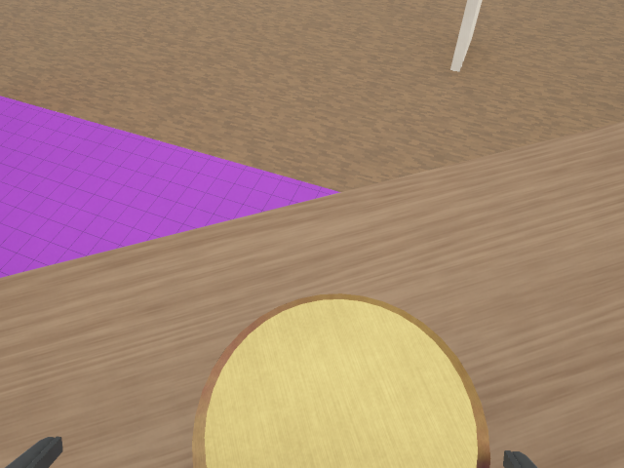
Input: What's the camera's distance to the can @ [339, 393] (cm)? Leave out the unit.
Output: 11.3
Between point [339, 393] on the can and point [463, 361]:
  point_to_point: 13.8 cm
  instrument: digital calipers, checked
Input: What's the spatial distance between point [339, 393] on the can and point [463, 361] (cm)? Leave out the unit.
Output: 13.8
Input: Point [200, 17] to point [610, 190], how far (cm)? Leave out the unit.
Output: 211.1
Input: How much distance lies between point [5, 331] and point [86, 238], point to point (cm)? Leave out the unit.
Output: 6.9
